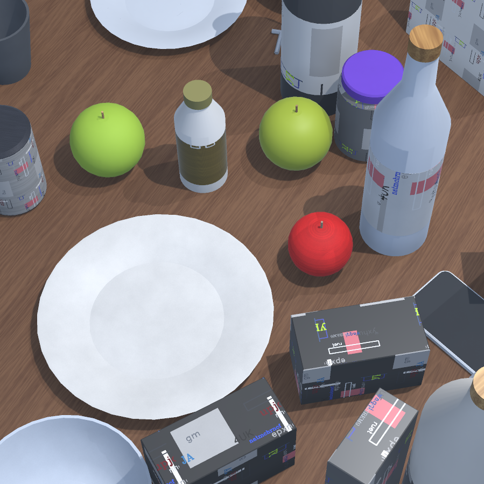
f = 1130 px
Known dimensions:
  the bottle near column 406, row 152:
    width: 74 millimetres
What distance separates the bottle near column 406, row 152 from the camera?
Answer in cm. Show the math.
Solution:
Physical size = 7.4 cm (your figure)
Edge pixels: (371, 132), (445, 148)
Size in pixels = √((445 − 371)² + (148 − 132)²) = 76 px
Depth = focal length × physical size ÷ size in pixels = 1130 × 7.4 ÷ 76 = 110.0 cm
